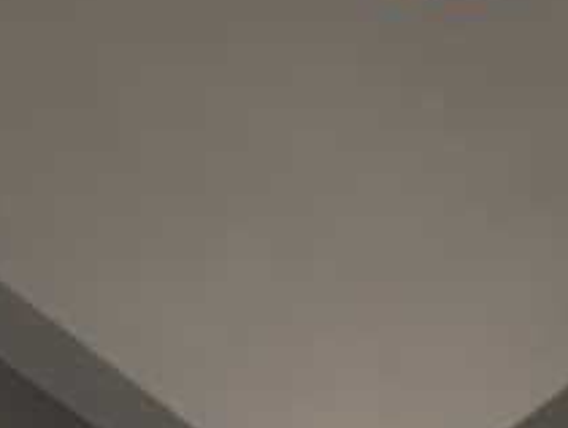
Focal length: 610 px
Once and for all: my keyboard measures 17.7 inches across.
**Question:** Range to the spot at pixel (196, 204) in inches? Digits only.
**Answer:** 5.1

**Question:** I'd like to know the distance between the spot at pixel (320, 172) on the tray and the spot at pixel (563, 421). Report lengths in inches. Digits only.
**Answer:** 3.6

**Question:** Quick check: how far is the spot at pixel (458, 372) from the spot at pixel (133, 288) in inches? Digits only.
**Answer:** 3.1

